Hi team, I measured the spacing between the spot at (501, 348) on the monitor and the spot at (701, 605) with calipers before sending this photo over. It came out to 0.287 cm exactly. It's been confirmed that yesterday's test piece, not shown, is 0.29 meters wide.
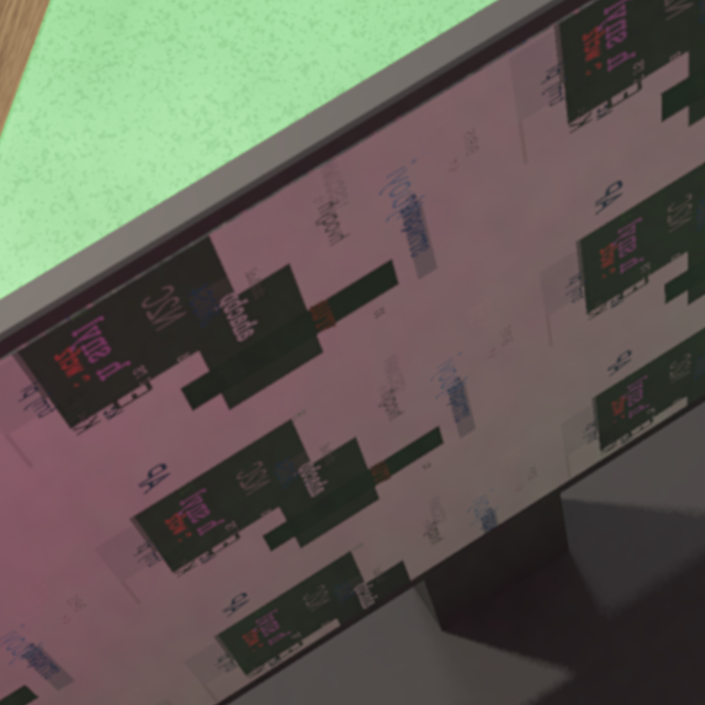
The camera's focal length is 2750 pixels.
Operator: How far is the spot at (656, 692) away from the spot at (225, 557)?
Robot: 0.28 meters
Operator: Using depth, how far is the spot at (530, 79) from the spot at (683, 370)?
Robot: 0.275 meters
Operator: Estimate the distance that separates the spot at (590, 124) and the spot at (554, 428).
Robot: 0.207 meters
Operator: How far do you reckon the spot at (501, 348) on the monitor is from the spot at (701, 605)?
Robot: 0.287 cm can't be right. It looks like about 0.287 meters.
